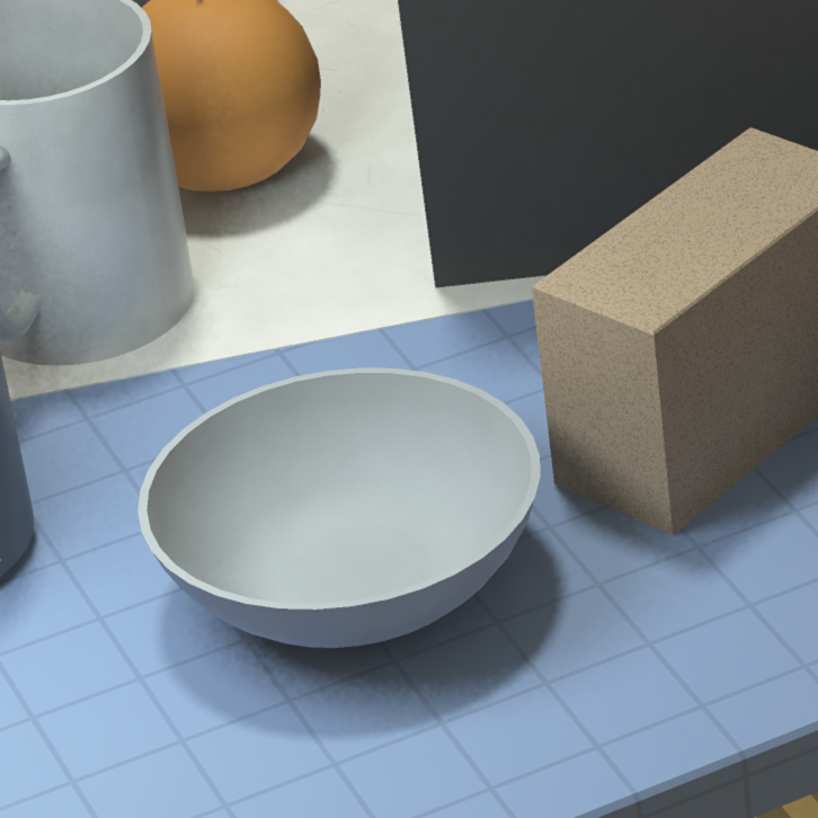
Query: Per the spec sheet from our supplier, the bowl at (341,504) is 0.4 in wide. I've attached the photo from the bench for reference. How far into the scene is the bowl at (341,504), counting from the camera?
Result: approx. 4.7ft
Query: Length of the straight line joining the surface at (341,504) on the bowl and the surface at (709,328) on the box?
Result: approx. 0.5ft
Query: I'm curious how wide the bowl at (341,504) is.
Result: That 0.4 in doesn't fit this picture. I'd estimate 0.4ft.
